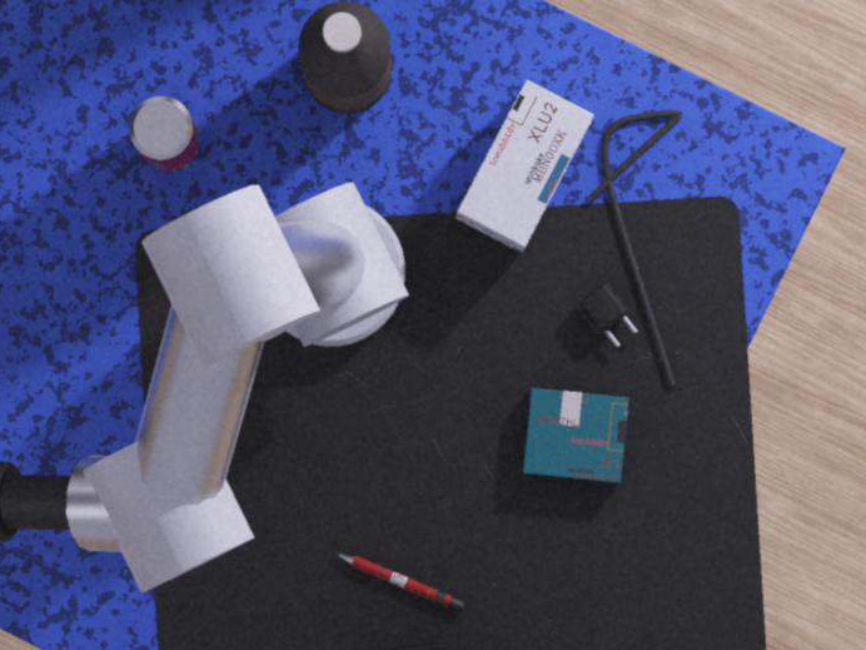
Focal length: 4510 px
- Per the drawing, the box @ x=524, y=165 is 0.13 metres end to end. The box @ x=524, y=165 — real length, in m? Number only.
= 0.13
